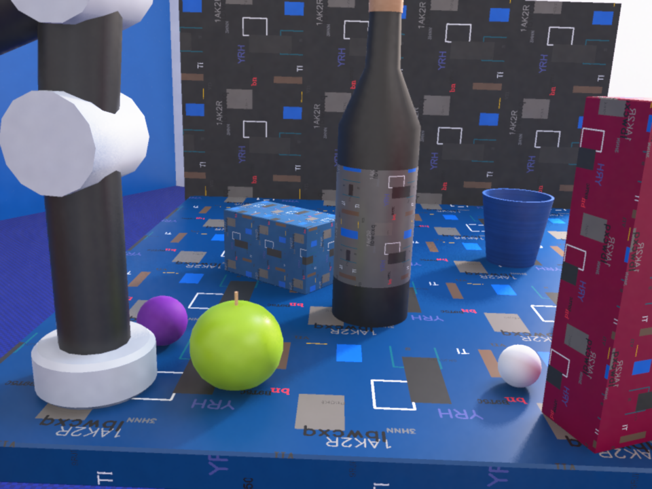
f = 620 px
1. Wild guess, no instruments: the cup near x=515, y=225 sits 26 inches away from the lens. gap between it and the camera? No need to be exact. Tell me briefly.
Depth: 30 inches.
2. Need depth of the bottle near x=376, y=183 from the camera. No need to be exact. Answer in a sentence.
It's about 22 inches away.
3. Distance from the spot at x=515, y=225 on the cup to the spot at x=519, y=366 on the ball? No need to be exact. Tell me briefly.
About 13 inches, straight-line.
